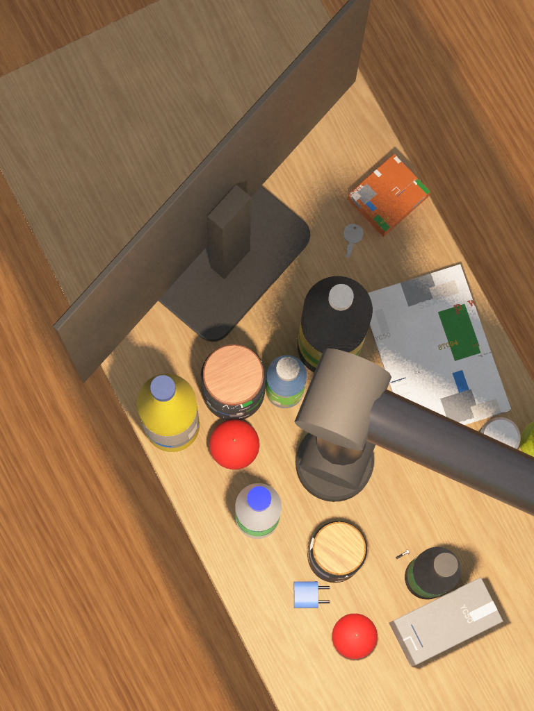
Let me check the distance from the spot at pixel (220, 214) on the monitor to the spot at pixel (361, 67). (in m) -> About 1.13 meters
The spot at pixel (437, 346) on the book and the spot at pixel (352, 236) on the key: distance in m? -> About 0.2 meters
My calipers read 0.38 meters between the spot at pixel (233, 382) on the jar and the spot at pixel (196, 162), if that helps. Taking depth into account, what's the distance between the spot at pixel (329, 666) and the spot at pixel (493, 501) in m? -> About 0.33 meters
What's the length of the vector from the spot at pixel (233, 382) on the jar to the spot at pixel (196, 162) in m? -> 0.38 meters
